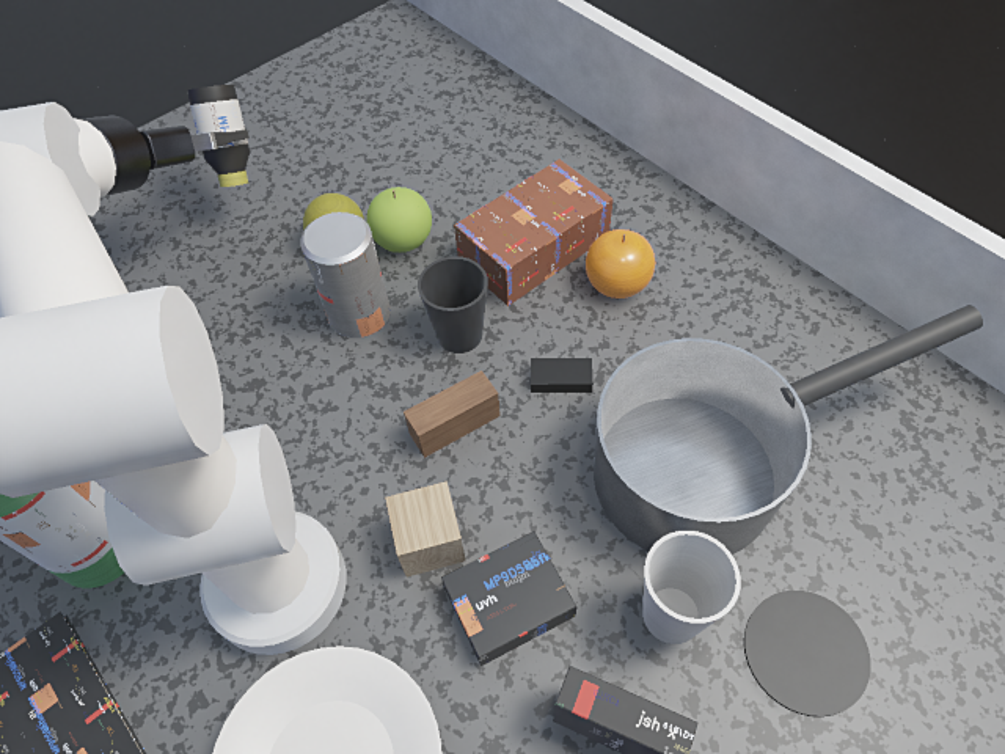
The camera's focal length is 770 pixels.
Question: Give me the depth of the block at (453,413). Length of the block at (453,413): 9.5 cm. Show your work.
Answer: Actual span ≈ 9.5 cm (from the question)
Edges: (410, 436), (495, 390)
Apparent span = √((495 − 410)² + (436 − 390)²) = 97 px
Depth = focal length × actual span ÷ apparent span = 770 × 9.5 ÷ 97 = 75.4 cm
